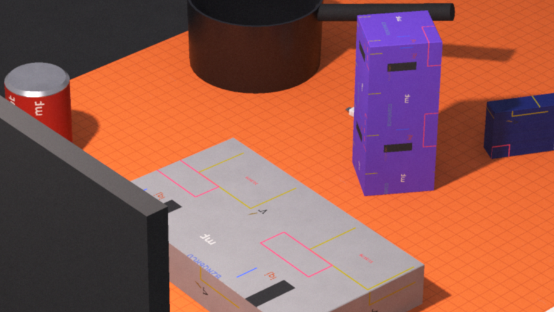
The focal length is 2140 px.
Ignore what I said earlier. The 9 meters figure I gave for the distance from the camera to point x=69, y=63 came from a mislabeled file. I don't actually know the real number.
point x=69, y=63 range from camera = 4.2 meters
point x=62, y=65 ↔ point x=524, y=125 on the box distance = 1.8 meters
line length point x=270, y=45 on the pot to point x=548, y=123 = 0.4 meters
